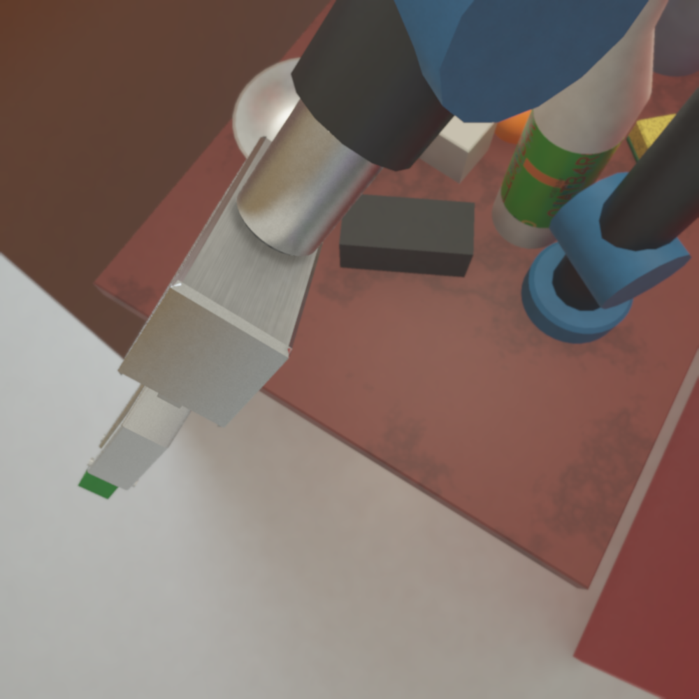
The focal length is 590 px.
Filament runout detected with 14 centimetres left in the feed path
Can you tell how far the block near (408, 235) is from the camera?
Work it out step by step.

Actual span ~ 12.3 cm
Edges: (340, 230), (473, 240)
Span in pixels = sqrt((473 - 340)**2 + (240 - 230)**2) = 133 px
Distance = focal length * actual span / span in pixels = 590 * 12.3 / 133 = 54.6 cm
